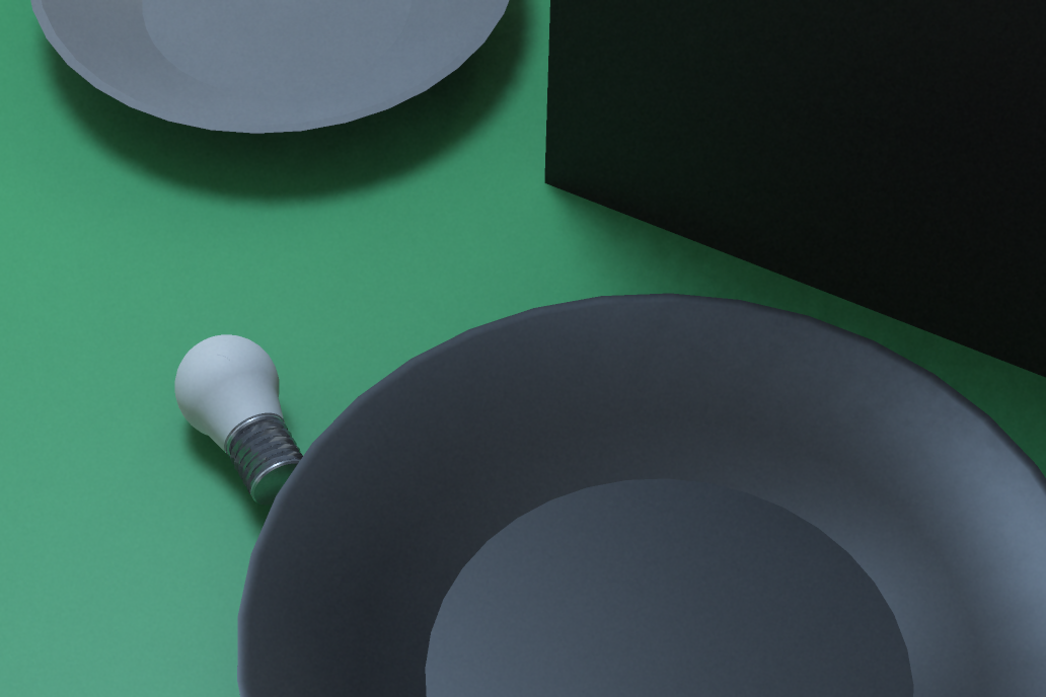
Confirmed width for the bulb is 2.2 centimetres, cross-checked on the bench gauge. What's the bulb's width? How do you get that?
Real span ≈ 2.2 cm (from the question)
No estimate is needed, so the answer is 2.2 cm.
